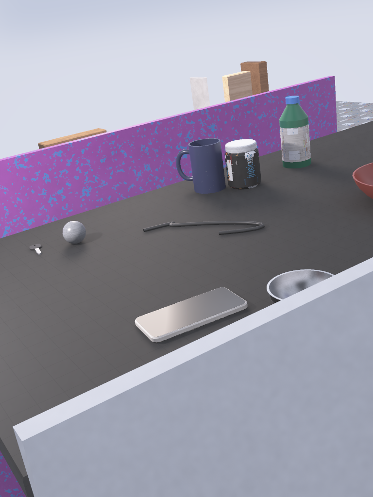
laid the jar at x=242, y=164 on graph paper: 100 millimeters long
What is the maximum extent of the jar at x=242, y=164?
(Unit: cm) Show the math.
True size = 10.0 cm (from the question)
Answer: 10.0 cm
